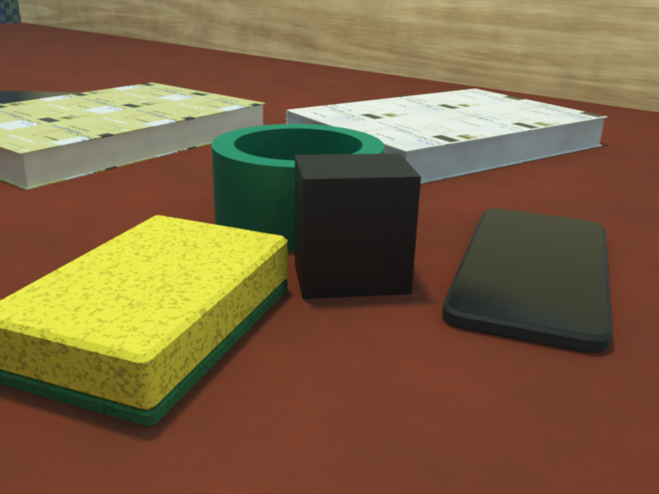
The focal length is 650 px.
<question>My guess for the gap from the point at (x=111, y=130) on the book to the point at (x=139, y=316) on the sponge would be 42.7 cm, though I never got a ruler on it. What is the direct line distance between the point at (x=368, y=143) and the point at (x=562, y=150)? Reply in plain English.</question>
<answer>Straight line: 25 cm.</answer>
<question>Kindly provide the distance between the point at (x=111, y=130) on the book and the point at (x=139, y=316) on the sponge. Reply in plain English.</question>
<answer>The distance is about 30.5 cm.</answer>
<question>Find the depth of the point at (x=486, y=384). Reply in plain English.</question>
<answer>The depth is 24.8 cm.</answer>
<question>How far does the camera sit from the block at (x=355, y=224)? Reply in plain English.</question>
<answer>Roughly 29.7 cm from the viewpoint.</answer>
